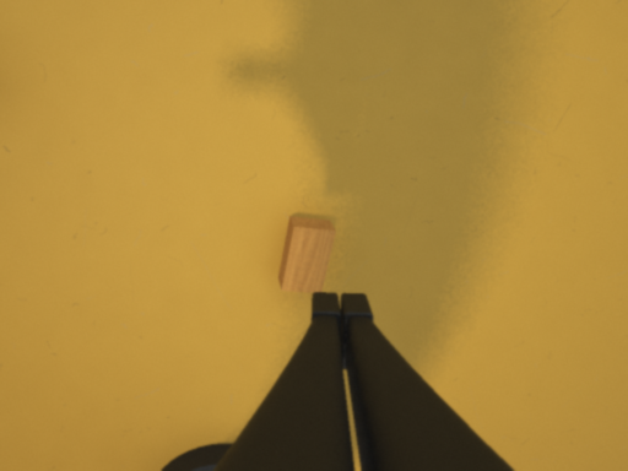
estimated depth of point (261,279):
284 mm
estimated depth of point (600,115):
284 mm
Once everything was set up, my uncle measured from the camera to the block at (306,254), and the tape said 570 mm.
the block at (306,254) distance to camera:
570 mm
